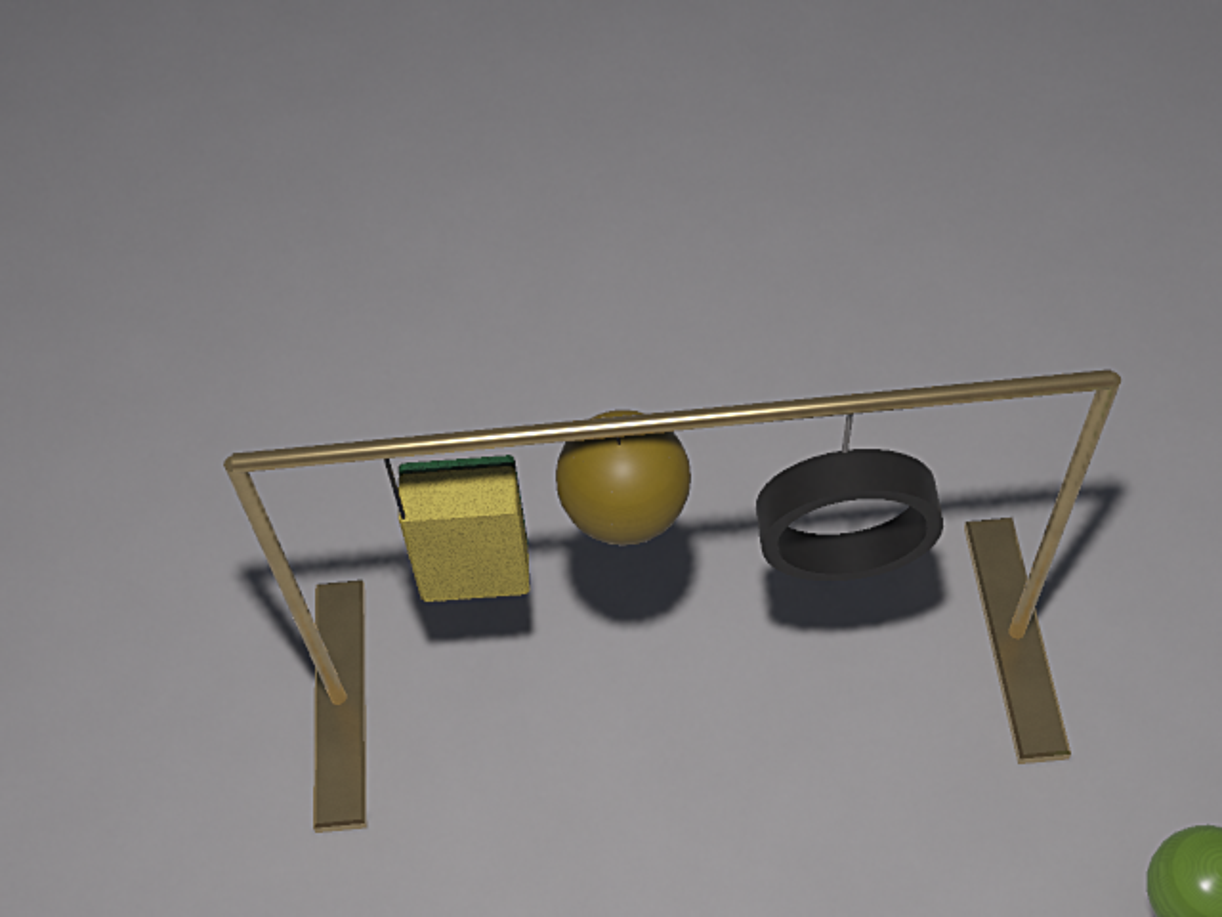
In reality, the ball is 64 mm wide.
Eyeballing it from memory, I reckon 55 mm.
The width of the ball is 64 mm.
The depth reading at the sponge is 839 mm.
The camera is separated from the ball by 786 mm.
